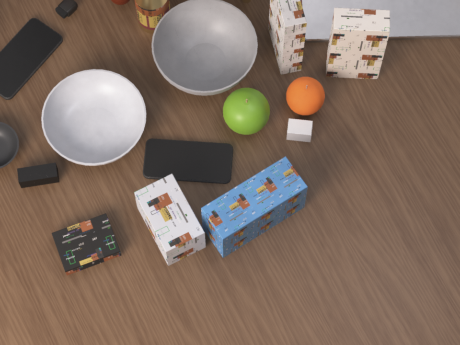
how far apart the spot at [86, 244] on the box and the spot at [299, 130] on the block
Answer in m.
0.41
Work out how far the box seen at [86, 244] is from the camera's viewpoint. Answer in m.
1.97
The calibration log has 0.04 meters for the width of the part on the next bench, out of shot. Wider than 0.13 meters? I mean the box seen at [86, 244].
no
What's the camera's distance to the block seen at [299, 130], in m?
2.04
